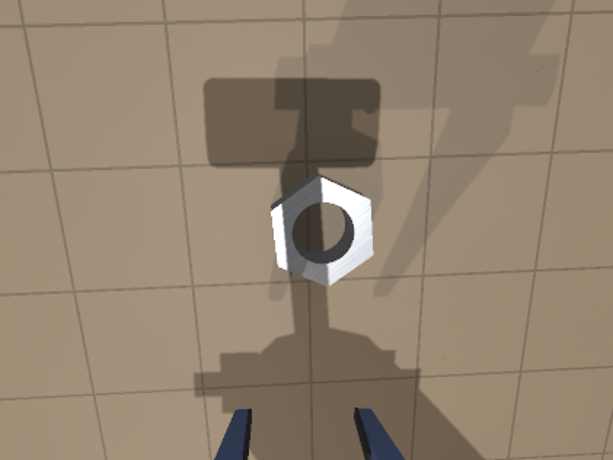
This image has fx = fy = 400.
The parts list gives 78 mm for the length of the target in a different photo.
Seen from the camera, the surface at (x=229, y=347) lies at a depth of 185 mm.
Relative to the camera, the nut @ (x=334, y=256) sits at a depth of 167 mm.
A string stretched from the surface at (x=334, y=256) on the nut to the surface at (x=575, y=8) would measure 136 mm.
